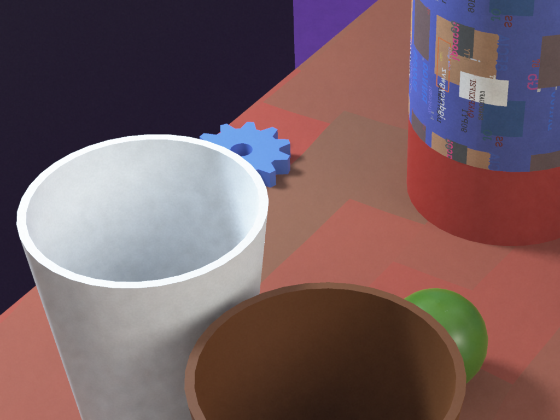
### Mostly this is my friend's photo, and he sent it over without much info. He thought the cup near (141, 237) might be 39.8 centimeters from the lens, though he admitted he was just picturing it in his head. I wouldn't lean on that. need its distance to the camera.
approx. 51.9 centimeters

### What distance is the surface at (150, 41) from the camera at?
approx. 113.9 centimeters

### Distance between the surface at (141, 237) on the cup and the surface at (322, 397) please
approx. 9.4 centimeters

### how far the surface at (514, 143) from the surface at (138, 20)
approx. 58.5 centimeters

